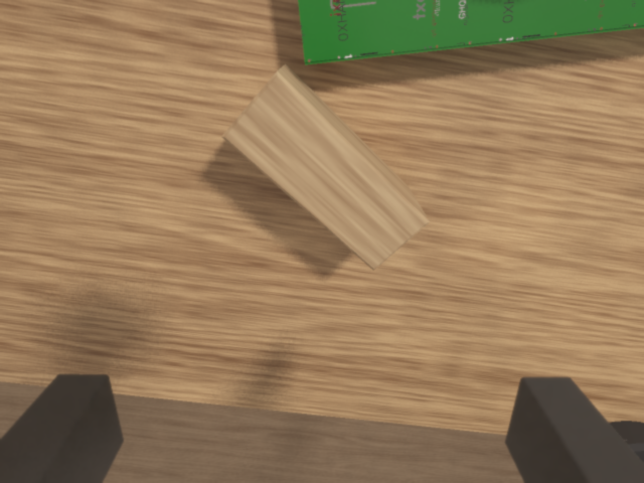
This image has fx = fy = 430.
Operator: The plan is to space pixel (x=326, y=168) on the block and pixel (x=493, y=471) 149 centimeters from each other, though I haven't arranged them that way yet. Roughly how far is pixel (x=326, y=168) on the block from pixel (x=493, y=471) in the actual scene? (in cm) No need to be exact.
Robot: 169 centimeters.
